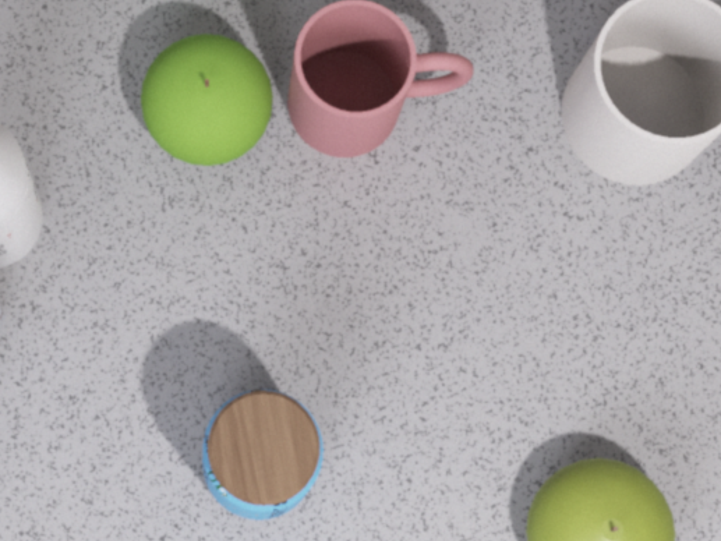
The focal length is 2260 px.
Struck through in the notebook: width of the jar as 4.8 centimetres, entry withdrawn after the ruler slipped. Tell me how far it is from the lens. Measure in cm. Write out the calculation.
Actual span ~ 6.2 cm
Edge pixels: (202, 454), (322, 454)
Span in the image = 322 - 202 = 120 px
Depth = focal length * actual span / span in the image = 2260 * 6.2 / 120 = 116.8 cm
